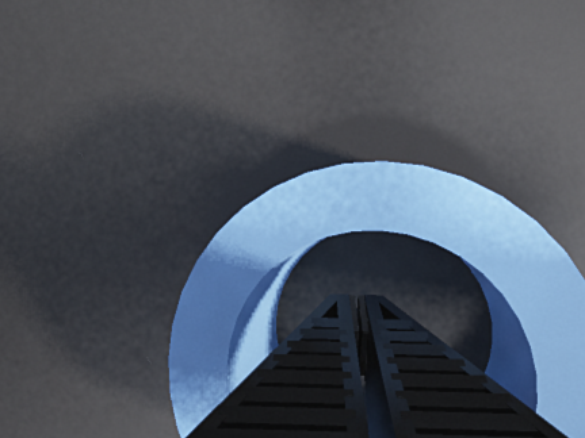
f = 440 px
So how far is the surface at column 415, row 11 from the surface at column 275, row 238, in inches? 3.8 inches
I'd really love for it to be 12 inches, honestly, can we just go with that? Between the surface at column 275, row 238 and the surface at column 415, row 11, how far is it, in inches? 3.8 inches
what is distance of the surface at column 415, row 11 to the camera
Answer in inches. 5.8 inches
